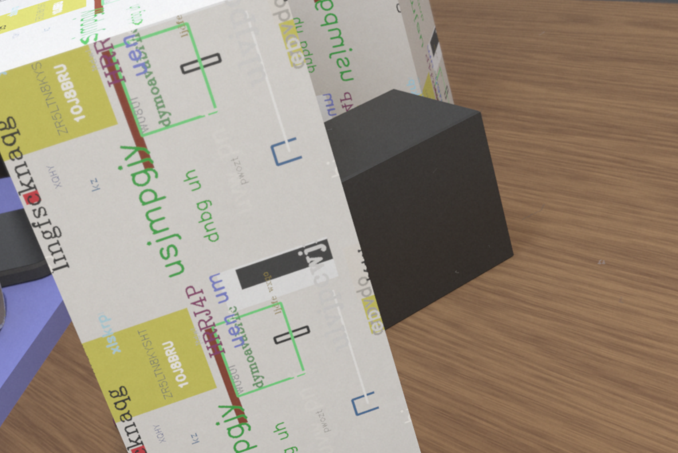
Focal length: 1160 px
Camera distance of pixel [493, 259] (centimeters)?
44.6 centimeters
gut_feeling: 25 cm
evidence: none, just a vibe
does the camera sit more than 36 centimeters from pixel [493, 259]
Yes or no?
yes
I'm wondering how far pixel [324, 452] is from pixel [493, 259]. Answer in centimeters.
21.7 centimeters
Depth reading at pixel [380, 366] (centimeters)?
23.6 centimeters
